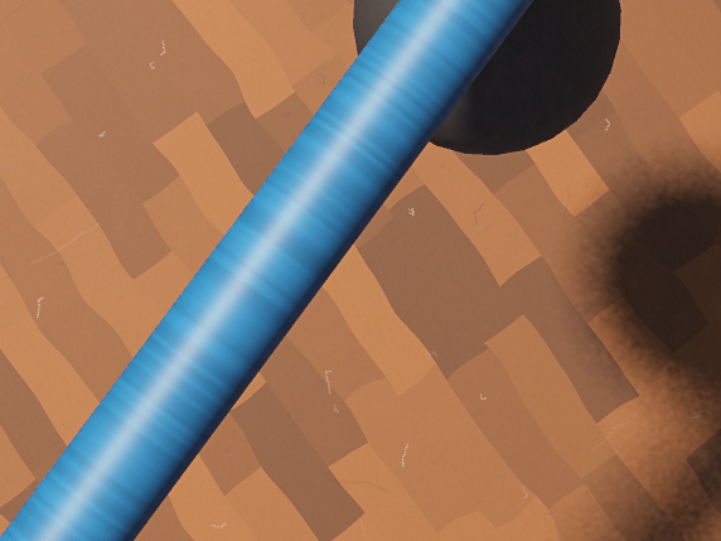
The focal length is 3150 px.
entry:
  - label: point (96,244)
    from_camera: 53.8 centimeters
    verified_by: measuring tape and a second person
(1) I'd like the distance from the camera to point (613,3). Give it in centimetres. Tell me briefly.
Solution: The camera is separated from point (613,3) by 42.2 centimeters.
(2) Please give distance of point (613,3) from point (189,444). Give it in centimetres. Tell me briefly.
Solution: Taking depth into account, point (613,3) and point (189,444) are 8.8 centimeters apart.
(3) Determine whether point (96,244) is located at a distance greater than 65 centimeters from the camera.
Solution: No.
